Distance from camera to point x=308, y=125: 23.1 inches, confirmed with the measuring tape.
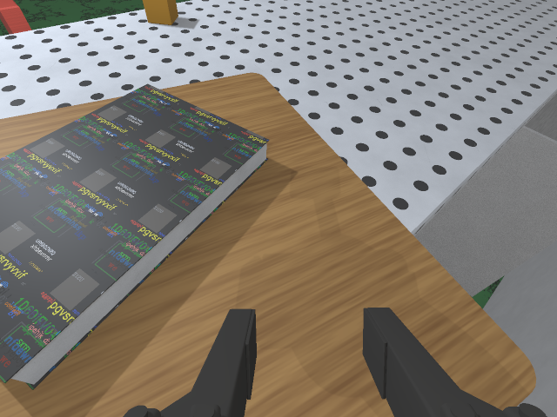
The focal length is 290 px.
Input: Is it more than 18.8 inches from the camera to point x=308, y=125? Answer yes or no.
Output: yes
